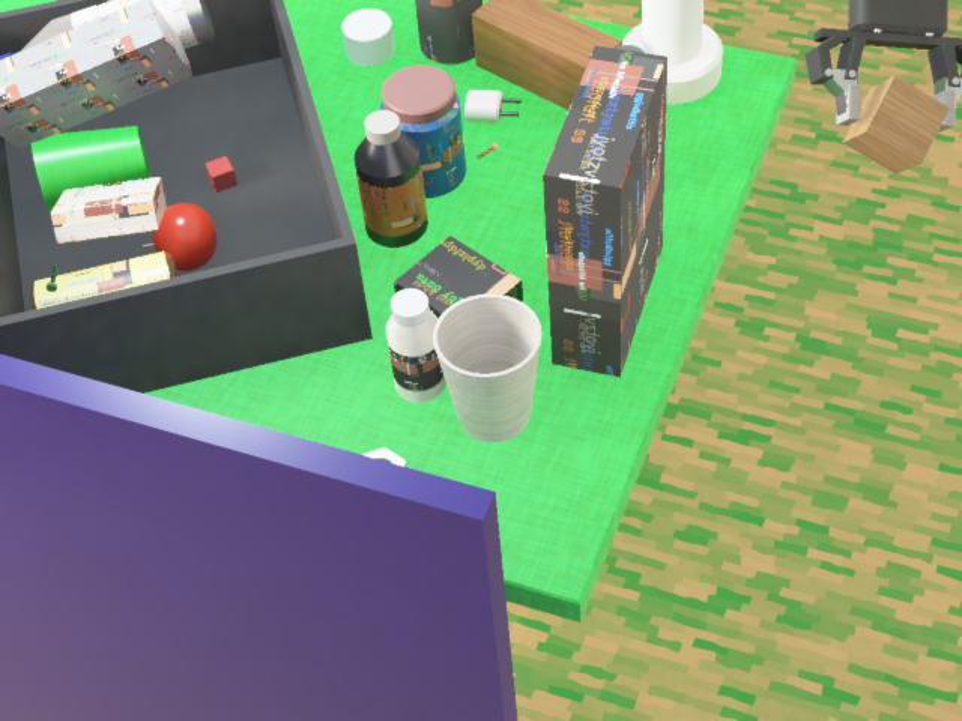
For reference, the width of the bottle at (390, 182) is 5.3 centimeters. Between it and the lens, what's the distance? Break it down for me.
Physical span ≈ 5.3 cm (given)
Edge pixels: (358, 184), (421, 173)
Apparent span = √((421 - 358)² + (184 - 173)²) = 64 px
Focal length ≈ 1700 px
Distance from the camera = focal length × physical span / apparent span = 1700 × 5.3 / 64 = 140.8 cm
